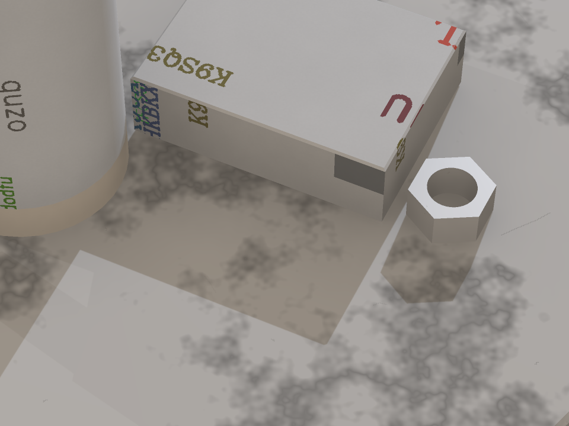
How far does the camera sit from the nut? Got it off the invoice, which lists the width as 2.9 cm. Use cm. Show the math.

Real size ≈ 2.9 cm (as stated)
Endpoints: (407, 199), (494, 199)
Size in the image = 494 − 407 = 87 px
Focal length ≈ 2090 px
Distance from the camera = focal length × real size ÷ size in the image = 2090 × 2.9 ÷ 87 = 69.7 cm
